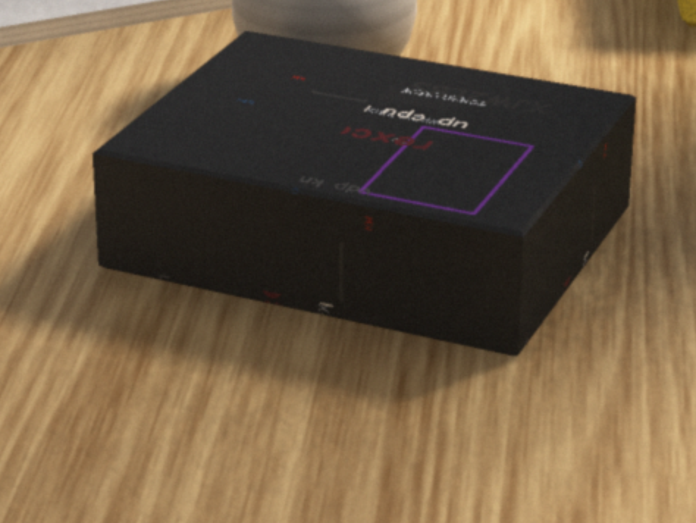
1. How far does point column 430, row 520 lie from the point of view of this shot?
381 mm
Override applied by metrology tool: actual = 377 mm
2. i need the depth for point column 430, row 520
377 mm
